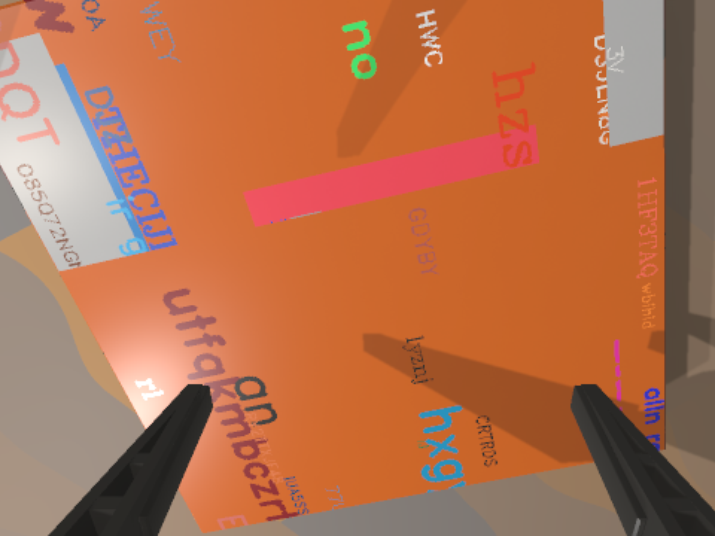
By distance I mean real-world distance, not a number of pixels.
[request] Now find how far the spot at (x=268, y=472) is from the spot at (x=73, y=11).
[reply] 16 cm.
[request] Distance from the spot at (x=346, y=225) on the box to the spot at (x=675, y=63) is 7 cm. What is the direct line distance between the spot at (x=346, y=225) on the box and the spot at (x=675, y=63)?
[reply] 7 cm.
